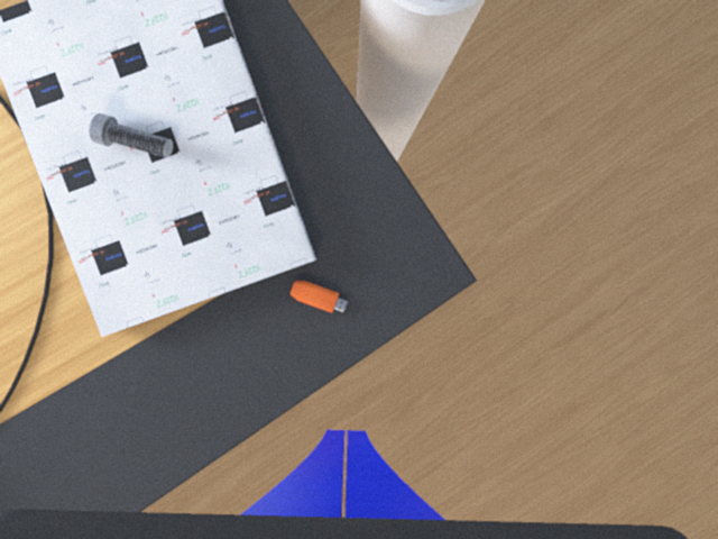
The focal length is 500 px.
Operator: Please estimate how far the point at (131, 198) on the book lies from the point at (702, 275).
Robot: 134.4 centimetres
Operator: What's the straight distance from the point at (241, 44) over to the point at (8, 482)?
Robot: 33.5 centimetres
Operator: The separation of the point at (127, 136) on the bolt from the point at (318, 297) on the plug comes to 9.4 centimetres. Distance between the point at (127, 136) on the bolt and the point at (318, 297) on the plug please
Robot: 9.4 centimetres
